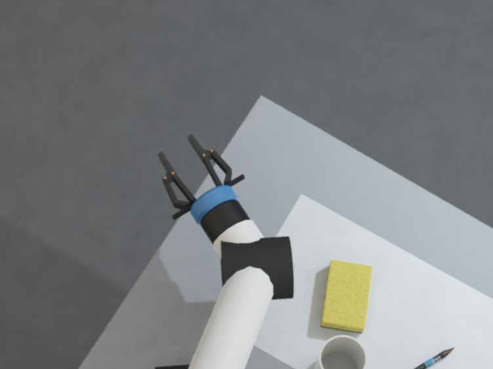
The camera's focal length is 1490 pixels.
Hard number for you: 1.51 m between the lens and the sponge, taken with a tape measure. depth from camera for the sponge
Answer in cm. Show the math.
Distance = 151.0 cm (from the question)
No estimate is needed, so the answer is 151.0 cm.
